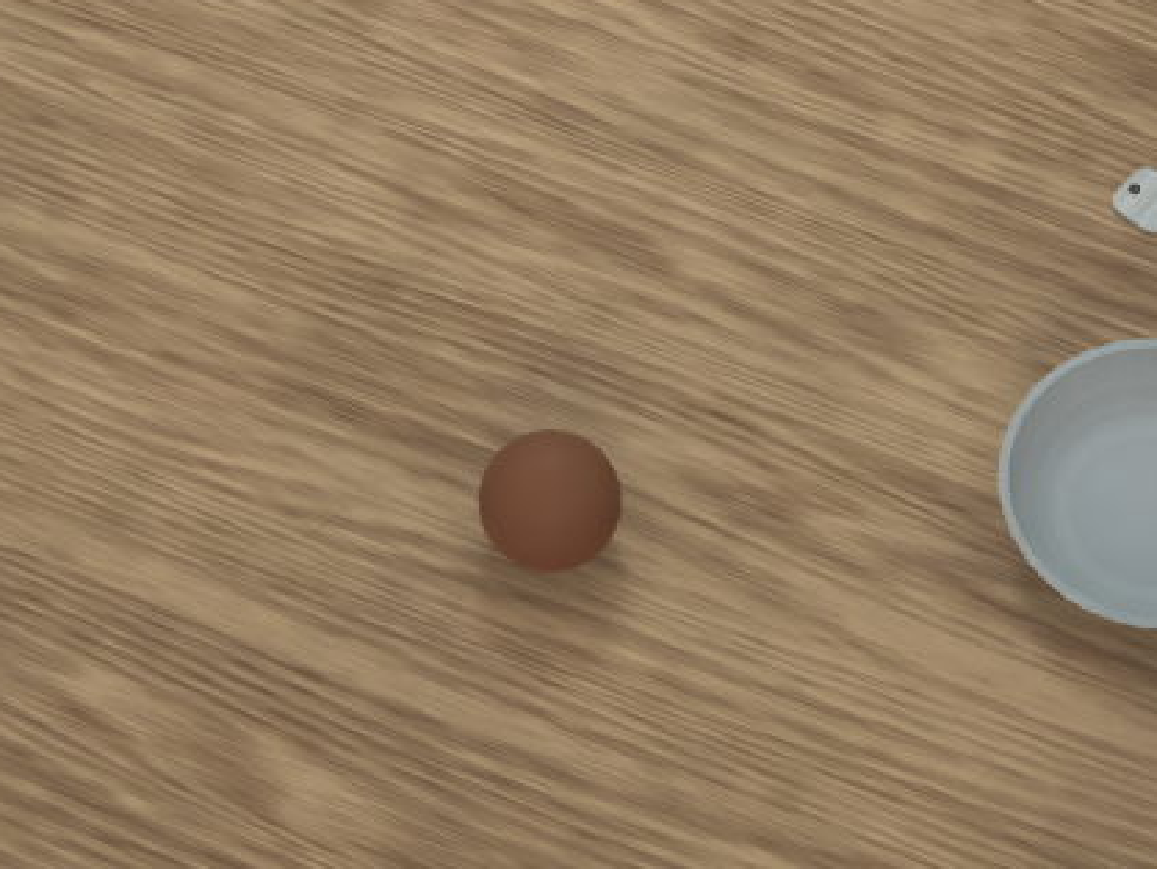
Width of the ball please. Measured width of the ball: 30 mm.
30 mm
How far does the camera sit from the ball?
843 mm
